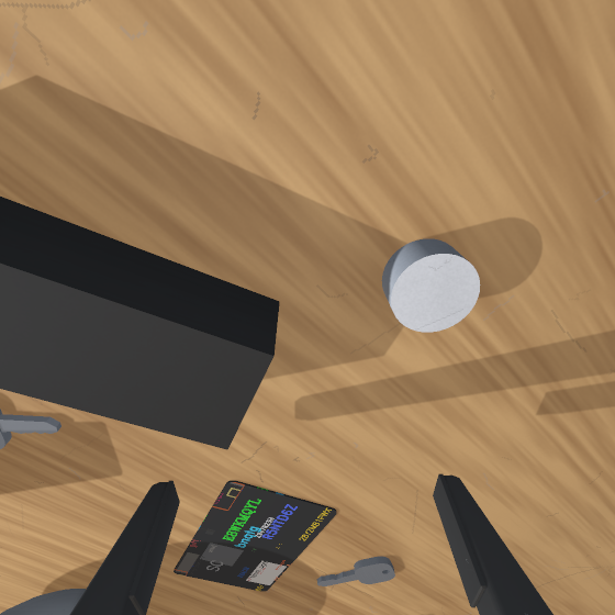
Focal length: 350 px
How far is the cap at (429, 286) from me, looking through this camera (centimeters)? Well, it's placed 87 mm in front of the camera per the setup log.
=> 8.7cm
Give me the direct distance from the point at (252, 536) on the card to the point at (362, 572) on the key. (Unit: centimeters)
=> 6cm
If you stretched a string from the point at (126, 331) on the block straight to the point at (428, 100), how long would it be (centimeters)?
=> 8.3cm
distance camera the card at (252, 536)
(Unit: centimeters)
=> 15.9cm
